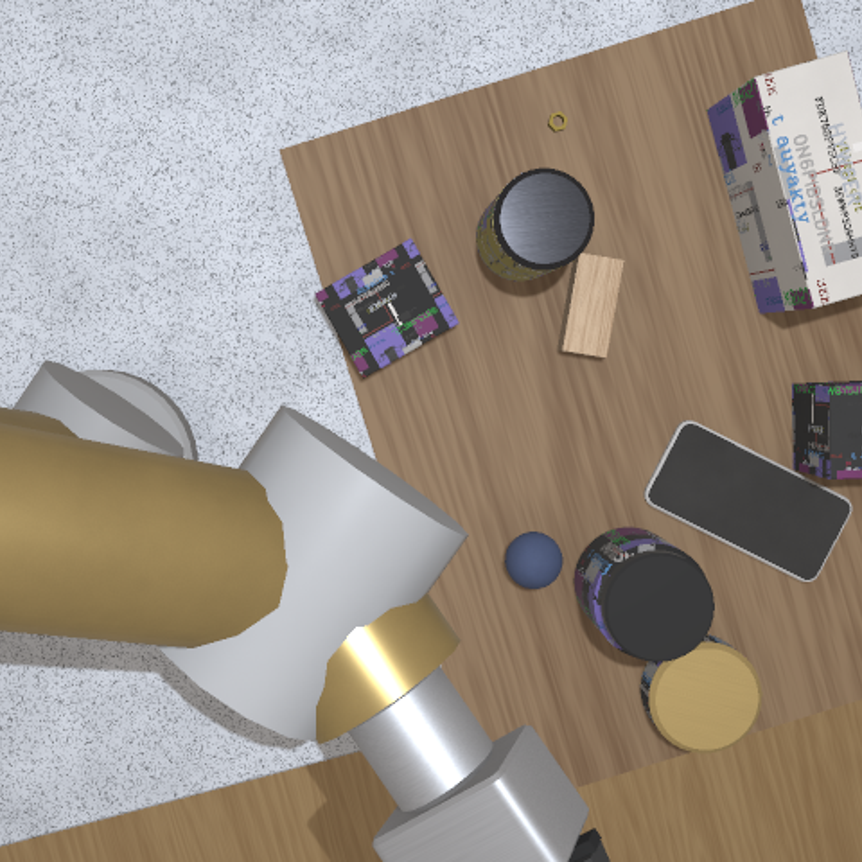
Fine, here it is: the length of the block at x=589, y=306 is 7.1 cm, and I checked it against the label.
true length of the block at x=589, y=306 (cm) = 7.1
